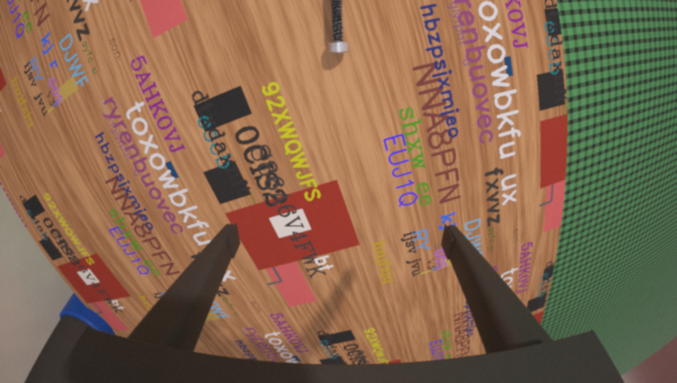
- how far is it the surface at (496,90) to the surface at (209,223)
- Roughly 24.9 centimeters
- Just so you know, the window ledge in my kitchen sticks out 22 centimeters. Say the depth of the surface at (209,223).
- Roughly 25 centimeters
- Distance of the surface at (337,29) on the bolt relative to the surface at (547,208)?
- Roughly 24.4 centimeters
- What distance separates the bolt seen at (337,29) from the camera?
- Roughly 17.7 centimeters
